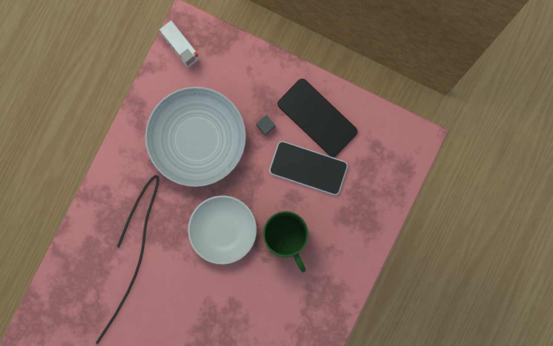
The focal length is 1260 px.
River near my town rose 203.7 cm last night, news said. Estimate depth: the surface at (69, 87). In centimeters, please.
331 cm

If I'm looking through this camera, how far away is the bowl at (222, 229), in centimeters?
242 cm

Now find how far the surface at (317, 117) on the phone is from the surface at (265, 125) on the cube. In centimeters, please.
10 cm

